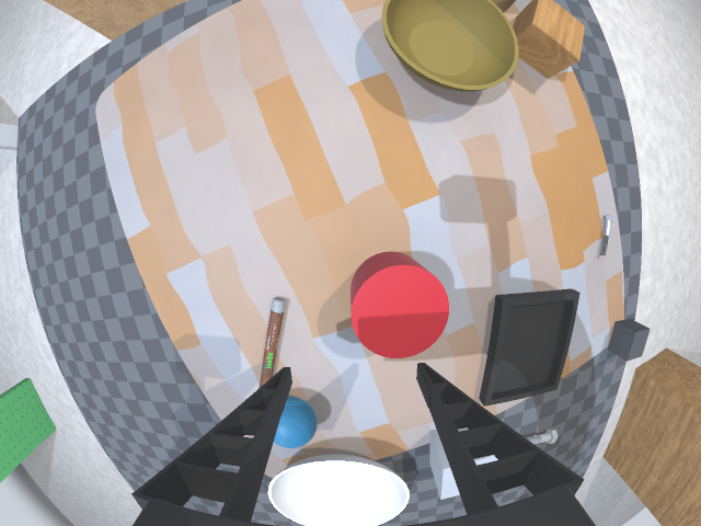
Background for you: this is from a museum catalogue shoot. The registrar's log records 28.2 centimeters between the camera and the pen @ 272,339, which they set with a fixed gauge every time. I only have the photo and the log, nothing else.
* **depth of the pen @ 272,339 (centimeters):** 28.2
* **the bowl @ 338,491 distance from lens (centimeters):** 33.9
